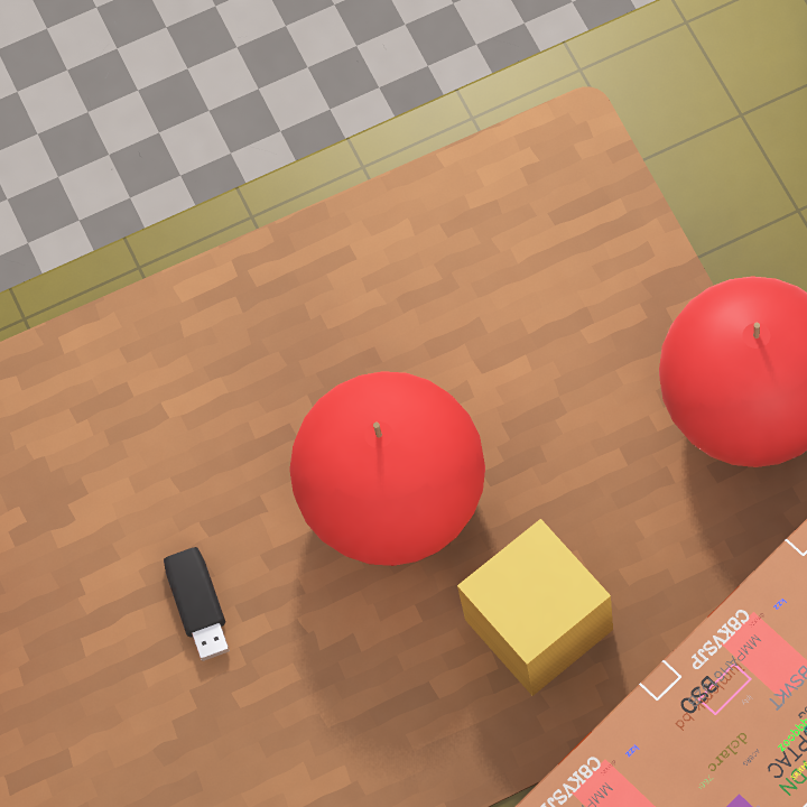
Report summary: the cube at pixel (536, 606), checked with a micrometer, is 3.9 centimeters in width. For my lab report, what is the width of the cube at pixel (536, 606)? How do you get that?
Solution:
True size = 3.9 cm (from the question)
No estimate is needed, so the answer is 3.9 cm.
